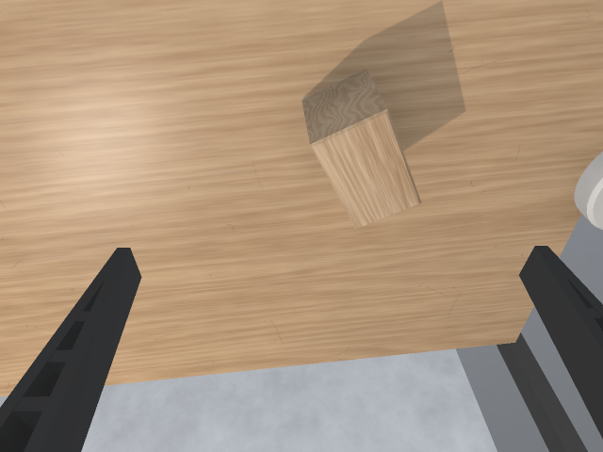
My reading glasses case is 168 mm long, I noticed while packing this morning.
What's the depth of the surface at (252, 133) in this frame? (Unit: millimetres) About 275 mm from the camera.
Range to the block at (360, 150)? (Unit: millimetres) The block at (360, 150) sits about 222 mm away.
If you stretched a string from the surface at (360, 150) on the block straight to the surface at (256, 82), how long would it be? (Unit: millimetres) That's roughly 82 mm.
